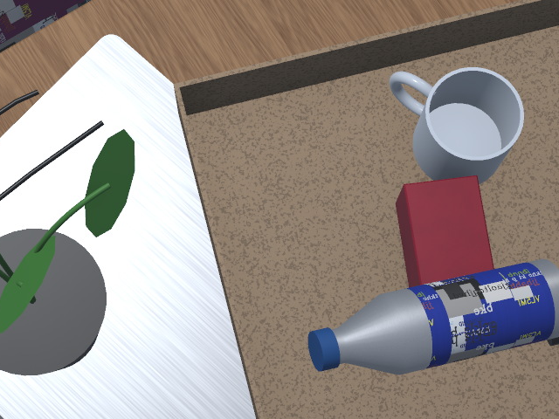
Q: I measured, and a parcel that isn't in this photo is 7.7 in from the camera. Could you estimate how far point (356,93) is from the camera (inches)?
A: 42.8 in
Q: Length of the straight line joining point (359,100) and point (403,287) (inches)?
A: 6.6 in
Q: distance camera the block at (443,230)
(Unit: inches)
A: 39.2 in
